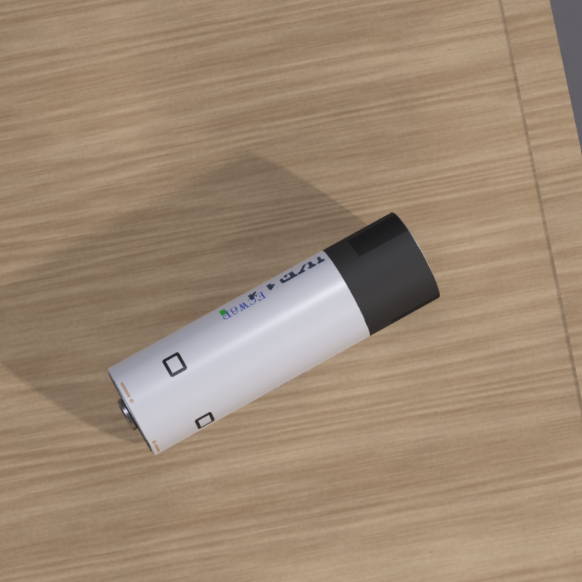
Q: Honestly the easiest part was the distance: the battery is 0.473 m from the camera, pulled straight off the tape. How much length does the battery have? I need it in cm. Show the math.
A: Depth ~ 47.3 cm (as stated)
Endpoints: (124, 415), (421, 251)
Size in pixels = sqrt((421 - 124)**2 + (415 - 251)**2) = 339 px
Focal length ~ 2810 px
Actual size = depth * size in pixels / focal length = 47.3 * 339 / 2810 = 5.7 cm
